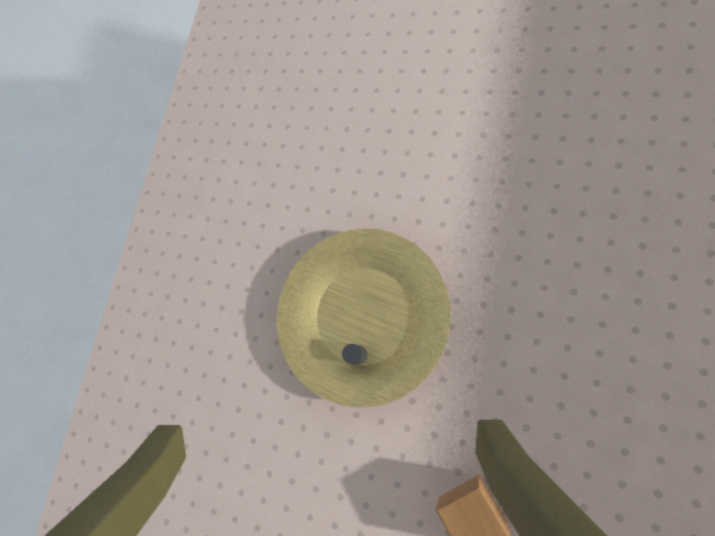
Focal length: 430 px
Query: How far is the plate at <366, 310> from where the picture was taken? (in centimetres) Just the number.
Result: 36
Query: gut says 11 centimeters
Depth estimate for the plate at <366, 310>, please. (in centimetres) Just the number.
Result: 36
